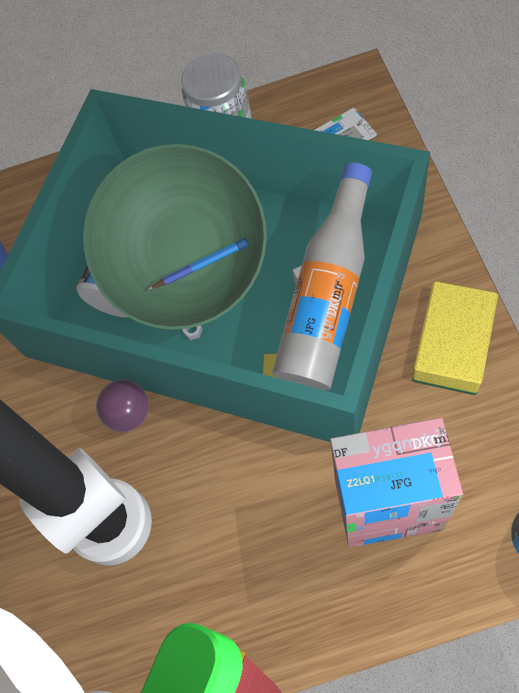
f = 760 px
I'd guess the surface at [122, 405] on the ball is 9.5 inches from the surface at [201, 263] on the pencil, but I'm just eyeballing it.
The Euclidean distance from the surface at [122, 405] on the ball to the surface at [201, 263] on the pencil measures 6.8 inches.
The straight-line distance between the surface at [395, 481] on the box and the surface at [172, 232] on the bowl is 15.5 inches.
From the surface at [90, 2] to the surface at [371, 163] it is 77.8 inches.
